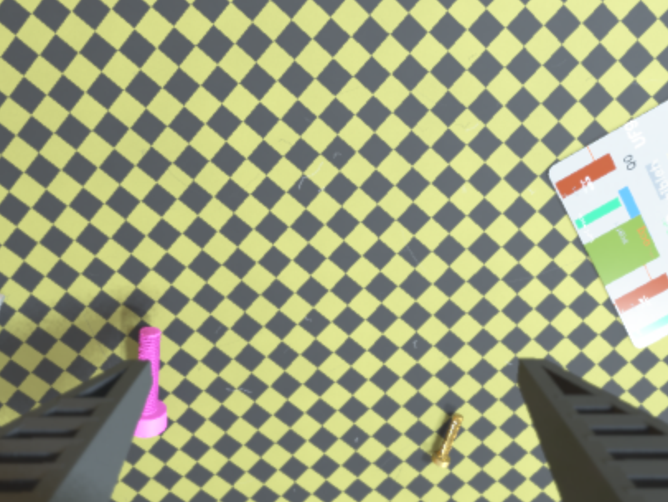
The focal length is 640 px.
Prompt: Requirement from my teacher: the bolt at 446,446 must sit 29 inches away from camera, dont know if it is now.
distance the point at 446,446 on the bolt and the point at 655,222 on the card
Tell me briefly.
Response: Close to 4.7 inches.

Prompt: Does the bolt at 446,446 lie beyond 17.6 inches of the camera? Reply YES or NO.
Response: NO

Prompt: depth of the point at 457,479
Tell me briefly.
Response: It's roughly 10.9 inches from the lens.

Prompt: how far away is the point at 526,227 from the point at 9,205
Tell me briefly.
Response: Straight line: 7.5 inches.

